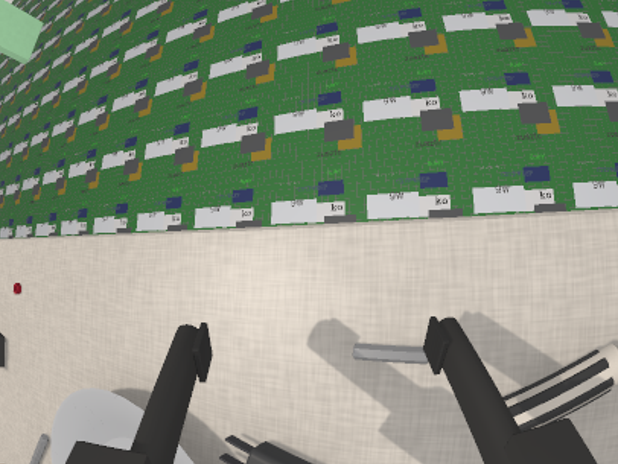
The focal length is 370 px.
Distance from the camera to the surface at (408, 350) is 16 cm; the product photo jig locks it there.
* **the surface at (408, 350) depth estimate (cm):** 16
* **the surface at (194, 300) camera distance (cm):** 21.3
